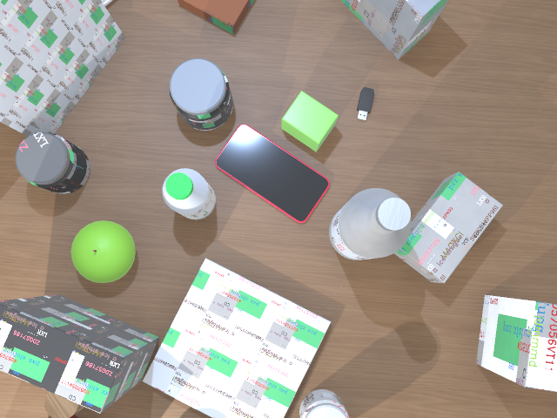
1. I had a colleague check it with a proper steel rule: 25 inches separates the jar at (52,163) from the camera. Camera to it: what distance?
25 inches
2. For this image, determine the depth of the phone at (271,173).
About 27.7 inches
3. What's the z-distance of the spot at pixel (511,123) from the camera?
About 28.1 inches
